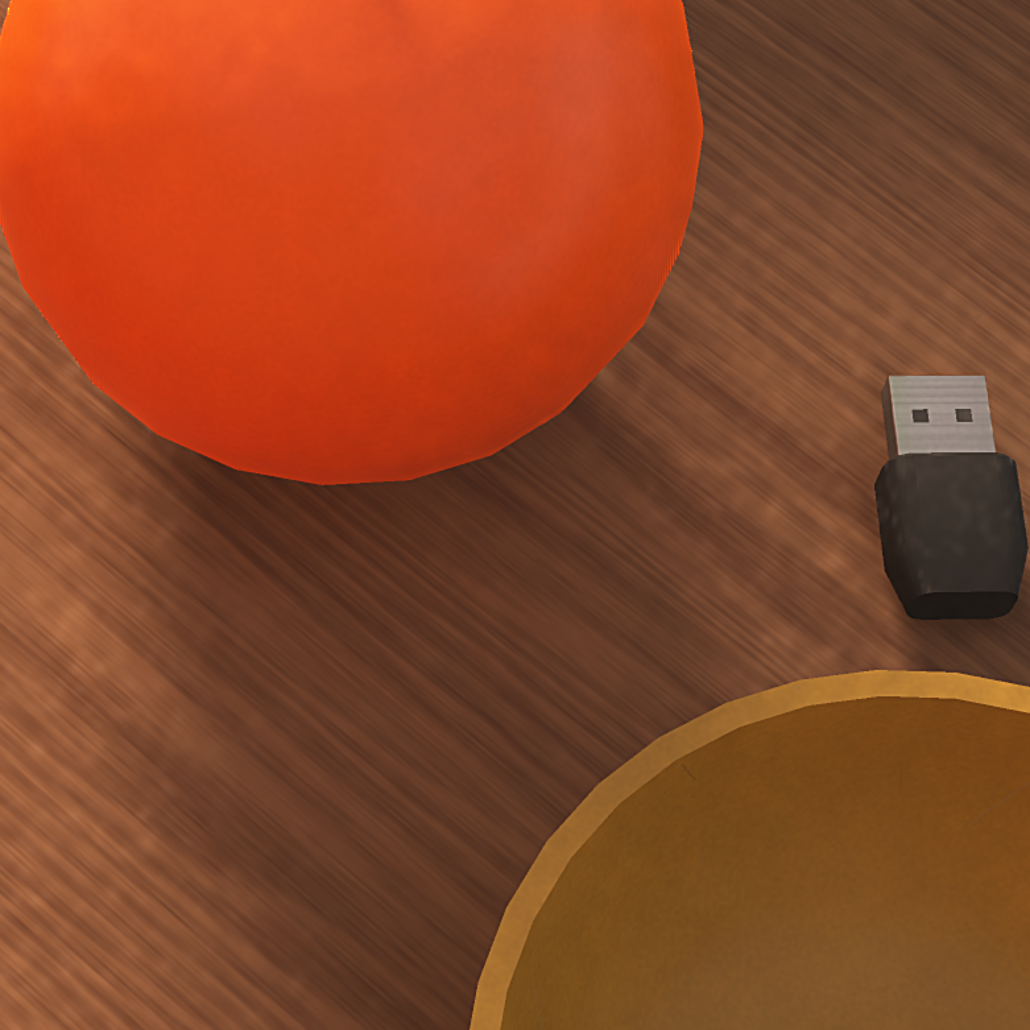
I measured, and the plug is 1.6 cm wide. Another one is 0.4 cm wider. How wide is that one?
2 cm
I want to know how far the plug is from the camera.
32.6 cm
